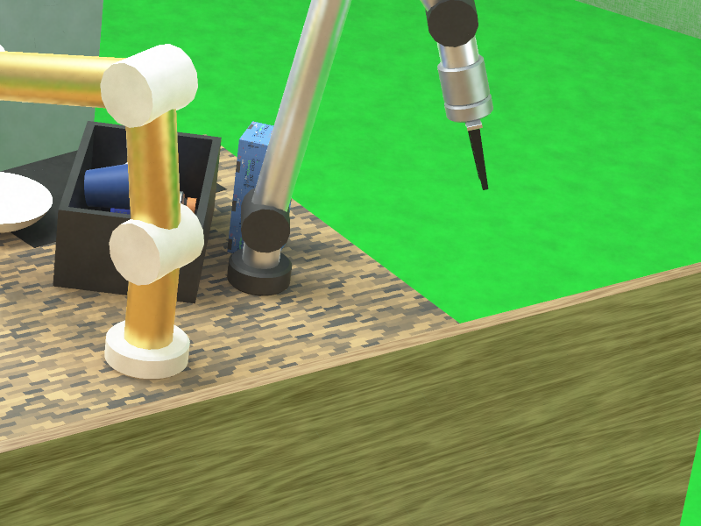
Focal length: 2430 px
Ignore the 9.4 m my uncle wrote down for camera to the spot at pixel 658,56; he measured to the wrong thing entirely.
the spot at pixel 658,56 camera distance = 6.3 m.
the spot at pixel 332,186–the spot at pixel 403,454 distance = 2.7 m.
